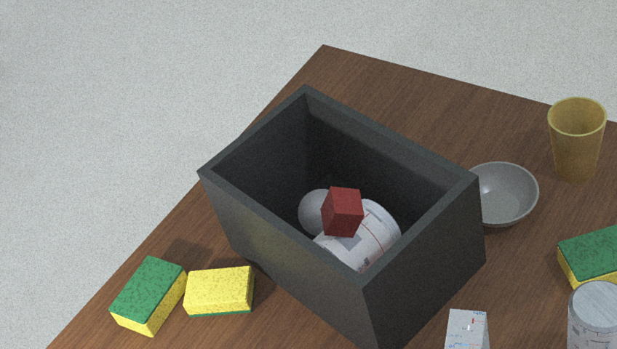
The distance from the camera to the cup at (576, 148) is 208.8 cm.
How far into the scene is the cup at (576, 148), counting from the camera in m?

2.088 meters

